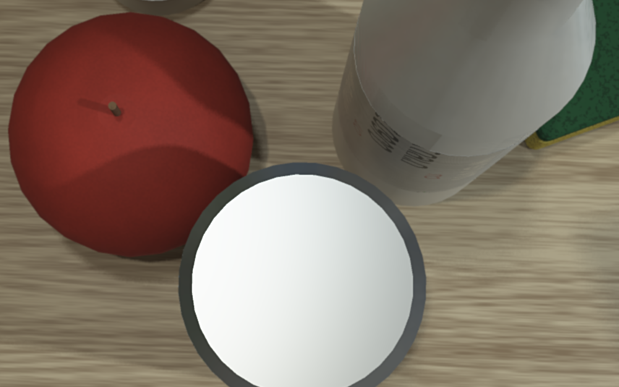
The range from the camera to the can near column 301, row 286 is 29 cm.
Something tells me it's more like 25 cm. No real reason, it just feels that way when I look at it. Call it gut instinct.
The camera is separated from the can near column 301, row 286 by 29 cm.
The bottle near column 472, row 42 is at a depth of 25 cm.
